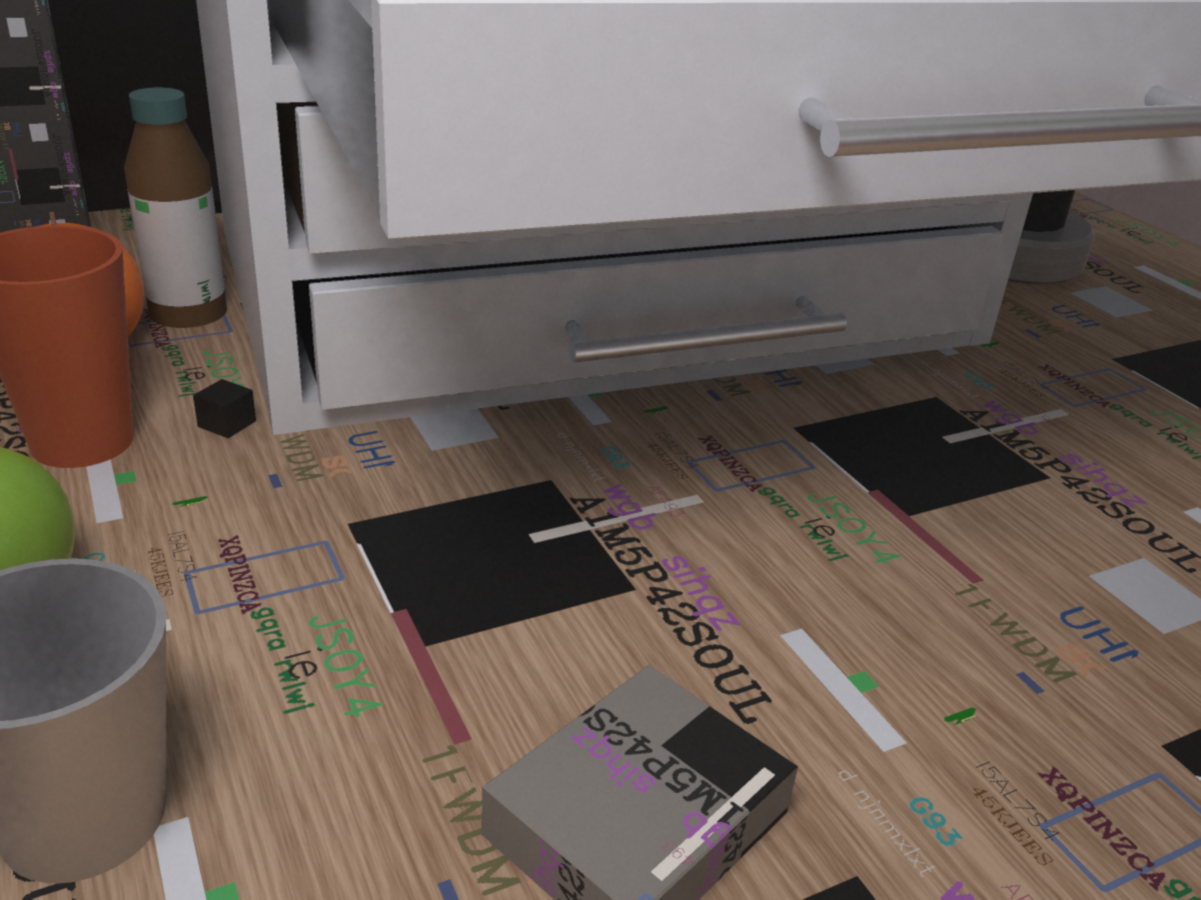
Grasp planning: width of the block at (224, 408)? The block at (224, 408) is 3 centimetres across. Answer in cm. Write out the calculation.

True size ≈ 3.0 cm (given)
No estimate is needed, so the answer is 3.0 cm.
